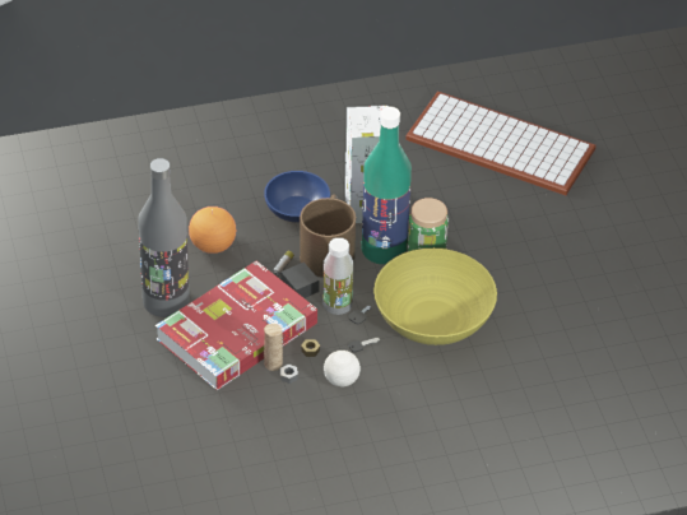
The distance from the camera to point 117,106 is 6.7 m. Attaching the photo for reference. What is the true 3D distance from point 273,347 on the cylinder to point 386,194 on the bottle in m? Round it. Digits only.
0.4
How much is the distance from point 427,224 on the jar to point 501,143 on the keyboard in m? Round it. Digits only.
0.4
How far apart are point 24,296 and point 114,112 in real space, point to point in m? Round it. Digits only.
1.8
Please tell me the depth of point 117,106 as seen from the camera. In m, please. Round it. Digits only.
6.7
